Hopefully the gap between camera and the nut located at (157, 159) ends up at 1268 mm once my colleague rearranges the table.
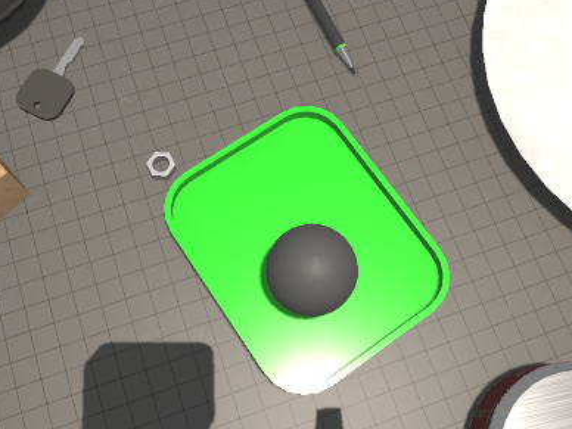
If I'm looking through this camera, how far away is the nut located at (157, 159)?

approximately 330 mm

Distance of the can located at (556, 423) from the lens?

approximately 270 mm

